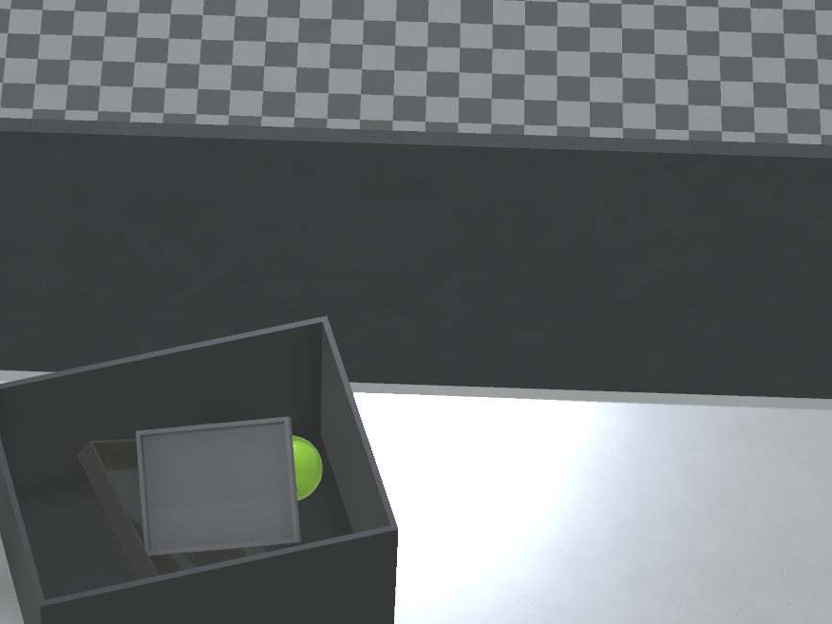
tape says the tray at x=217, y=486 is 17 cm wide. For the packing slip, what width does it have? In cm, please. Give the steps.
Physical size = 17.0 cm (from the question)
There's nothing to calculate: the width is 17.0 cm.
